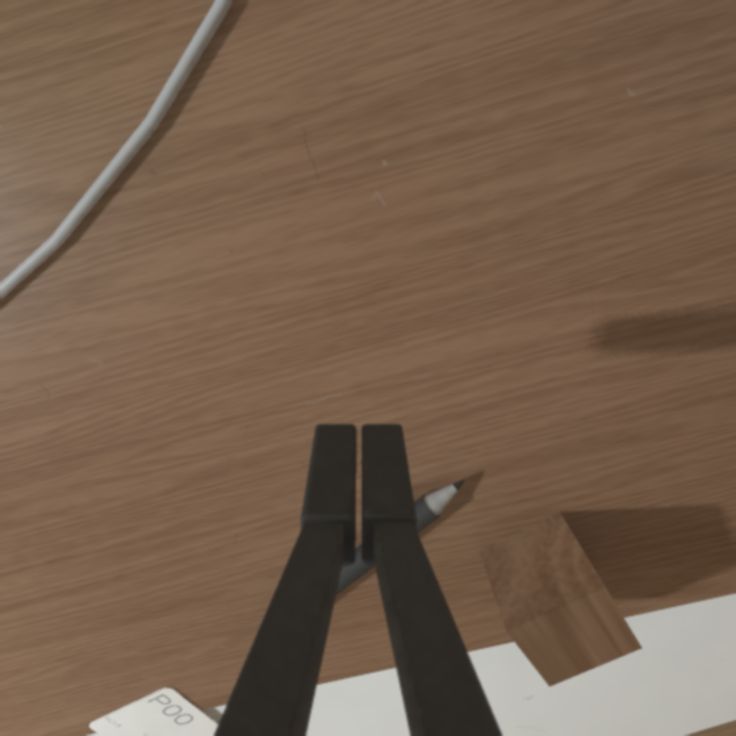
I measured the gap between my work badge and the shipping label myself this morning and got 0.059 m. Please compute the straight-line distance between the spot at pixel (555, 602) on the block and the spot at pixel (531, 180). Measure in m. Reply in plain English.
The straight-line distance between the spot at pixel (555, 602) on the block and the spot at pixel (531, 180) is 0.142 m.
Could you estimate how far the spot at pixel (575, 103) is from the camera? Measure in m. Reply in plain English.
The depth of the spot at pixel (575, 103) is 0.132 m.
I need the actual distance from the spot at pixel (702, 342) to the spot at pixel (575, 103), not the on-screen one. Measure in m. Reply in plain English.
The spot at pixel (702, 342) and the spot at pixel (575, 103) are 0.094 m apart.
